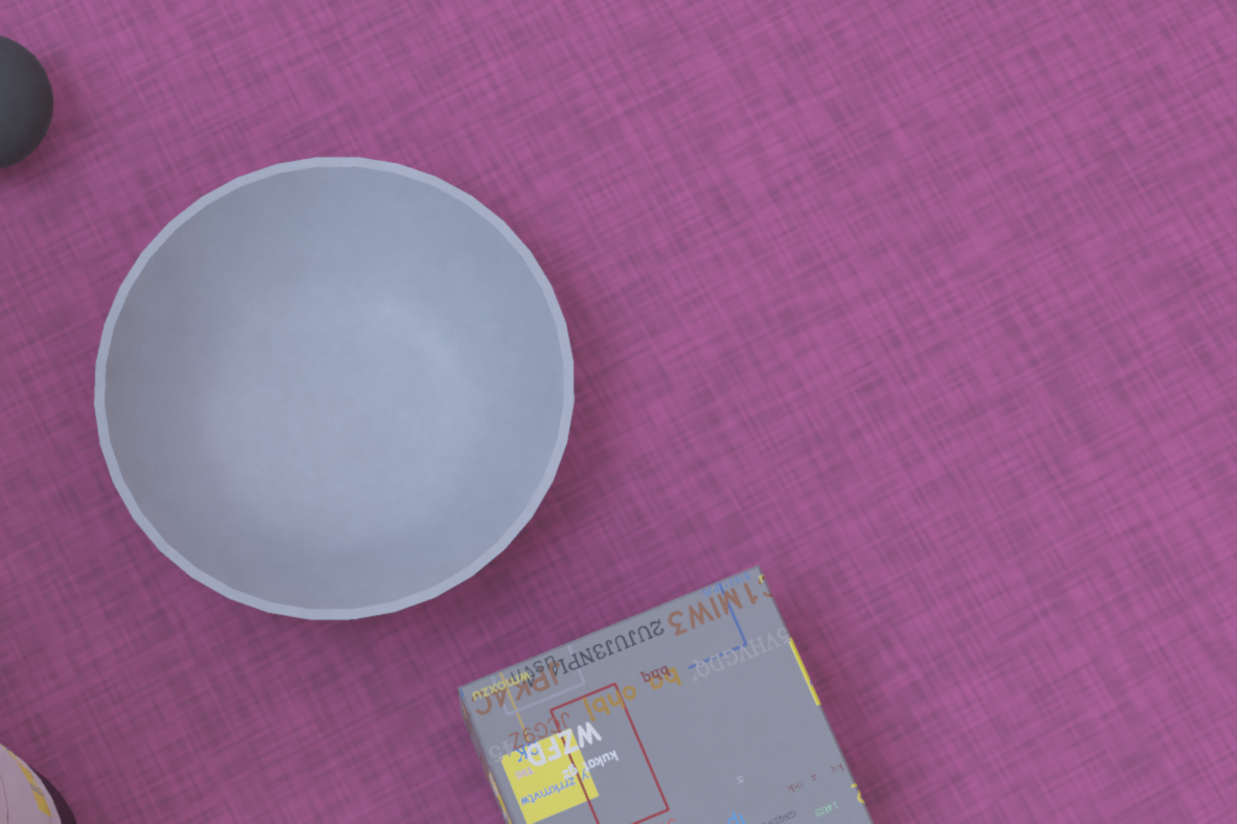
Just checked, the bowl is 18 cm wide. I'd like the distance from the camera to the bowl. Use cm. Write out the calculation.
True span = 18.0 cm (your figure)
Opposite edges: (95, 387), (572, 387)
Span in the image = 572 − 95 = 477 px
Focal length ≈ 2730 px
Depth = focal length × true span / span in the image = 2730 × 18.0 / 477 = 103.0 cm
